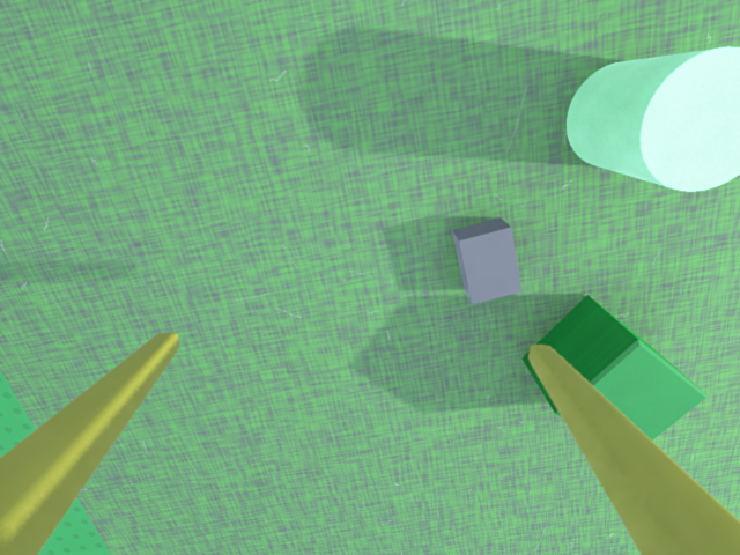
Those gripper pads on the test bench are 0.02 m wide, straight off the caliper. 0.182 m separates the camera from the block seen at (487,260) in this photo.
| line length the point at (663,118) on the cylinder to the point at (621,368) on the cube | 0.092 m |
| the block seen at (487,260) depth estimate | 0.182 m |
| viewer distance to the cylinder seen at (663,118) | 0.128 m |
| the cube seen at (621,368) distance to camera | 0.17 m |
